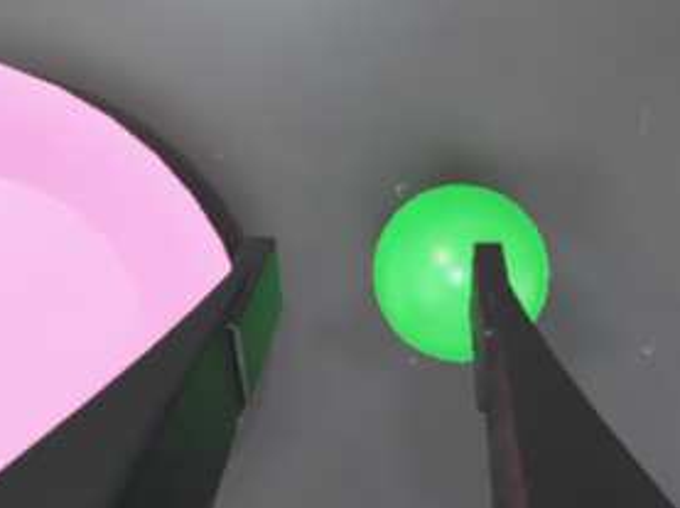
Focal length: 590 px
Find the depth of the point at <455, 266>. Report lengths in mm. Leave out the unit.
196
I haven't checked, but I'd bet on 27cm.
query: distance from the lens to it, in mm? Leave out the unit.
196
